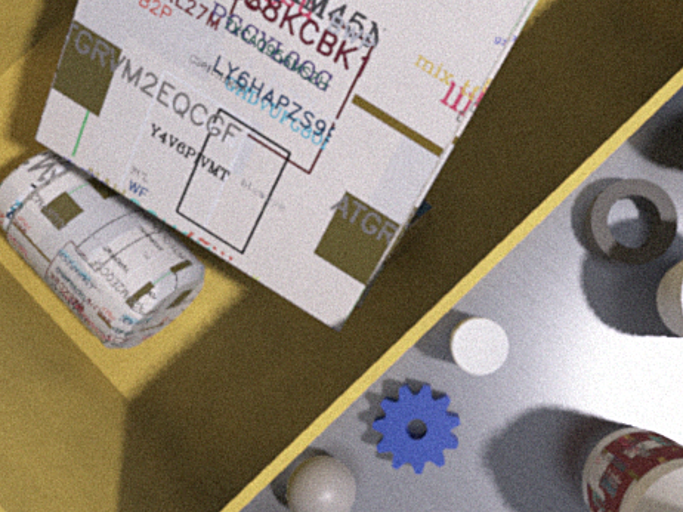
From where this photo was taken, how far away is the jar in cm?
roughly 39.3 cm
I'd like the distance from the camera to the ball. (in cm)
roughly 41.7 cm
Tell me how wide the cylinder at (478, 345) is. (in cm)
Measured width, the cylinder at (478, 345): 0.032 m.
3.2 cm
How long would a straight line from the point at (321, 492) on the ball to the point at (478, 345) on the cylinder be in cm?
roughly 12 cm
